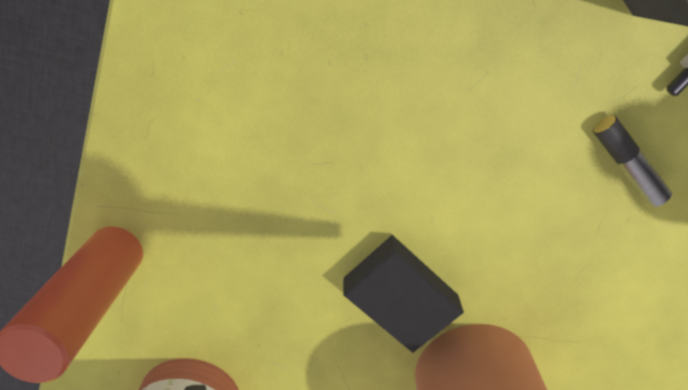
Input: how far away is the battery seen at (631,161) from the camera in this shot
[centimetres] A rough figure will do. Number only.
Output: 22
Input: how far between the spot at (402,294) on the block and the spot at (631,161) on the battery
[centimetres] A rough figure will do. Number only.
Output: 11
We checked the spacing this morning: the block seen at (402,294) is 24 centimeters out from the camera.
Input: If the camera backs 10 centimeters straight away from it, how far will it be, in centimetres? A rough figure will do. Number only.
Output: 34
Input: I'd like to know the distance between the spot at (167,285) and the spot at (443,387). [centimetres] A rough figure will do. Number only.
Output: 13
